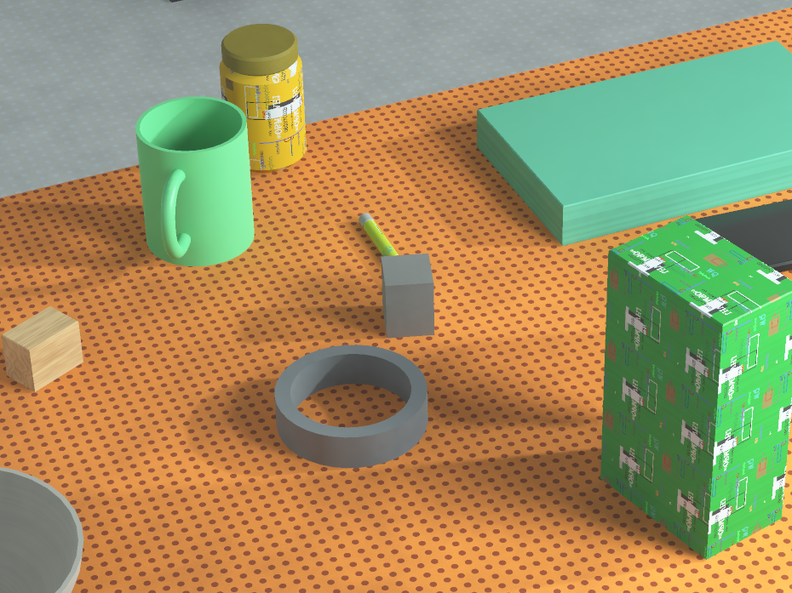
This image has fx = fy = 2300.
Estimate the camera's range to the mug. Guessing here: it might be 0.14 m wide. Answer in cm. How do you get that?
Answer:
Actual size ≈ 7.4 cm
Endpoints: (141, 185), (249, 177)
Size in pixels = √((249 - 141)² + (185 - 177)²) = 108 px
Depth = focal length · actual size / size in pixels = 2300 · 7.4 / 108 = 157.6 cm
